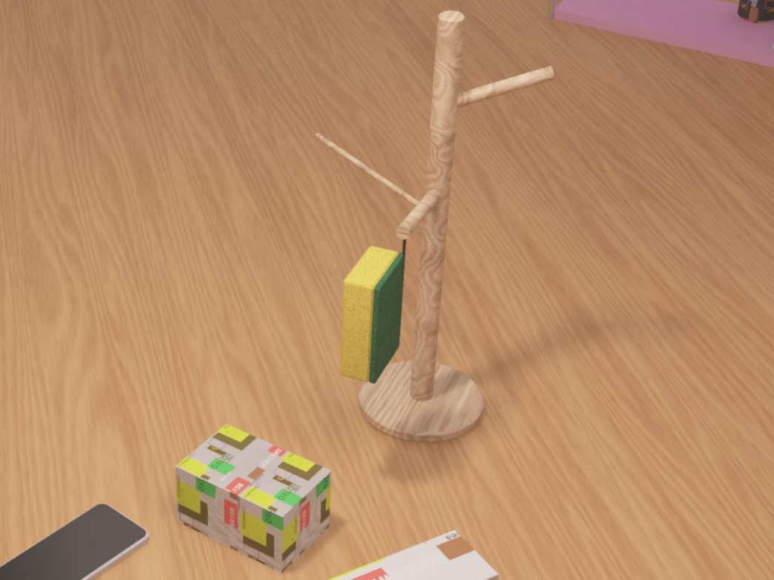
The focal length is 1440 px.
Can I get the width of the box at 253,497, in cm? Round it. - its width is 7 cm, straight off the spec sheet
7 cm wide.
